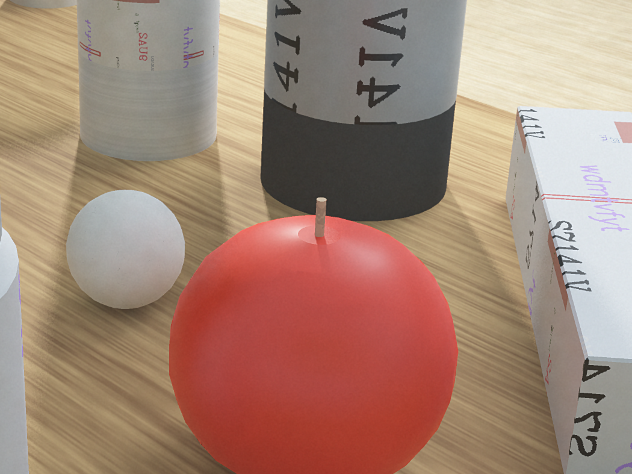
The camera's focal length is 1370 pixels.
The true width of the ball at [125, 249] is 3.9 cm.
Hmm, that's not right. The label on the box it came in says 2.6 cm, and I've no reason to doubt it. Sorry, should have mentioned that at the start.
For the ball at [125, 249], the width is 2.6 cm.
